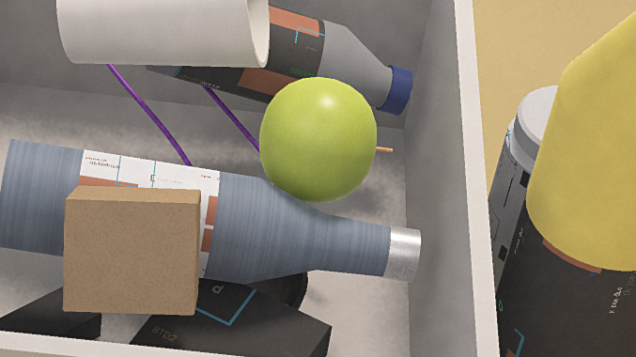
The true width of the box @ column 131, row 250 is 67 millimeters.
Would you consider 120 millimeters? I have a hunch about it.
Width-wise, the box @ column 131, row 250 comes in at 67 millimeters.
